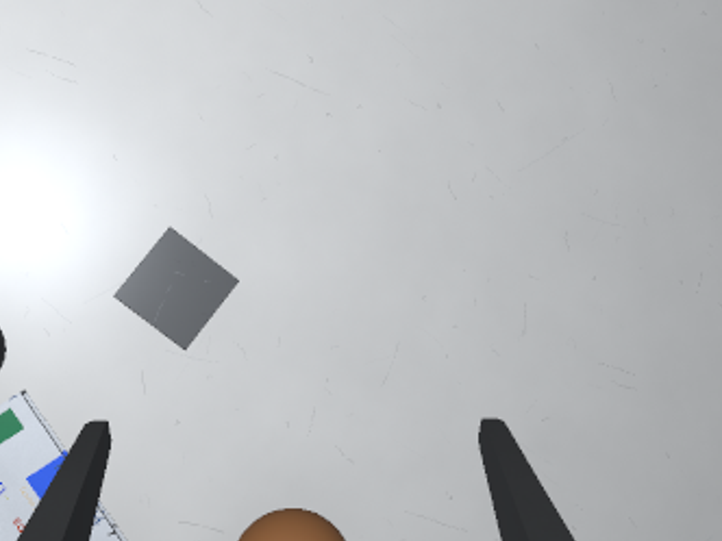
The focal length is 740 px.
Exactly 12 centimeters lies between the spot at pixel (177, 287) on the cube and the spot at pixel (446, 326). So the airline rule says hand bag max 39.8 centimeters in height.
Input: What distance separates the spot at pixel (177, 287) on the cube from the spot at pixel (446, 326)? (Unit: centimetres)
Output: 12
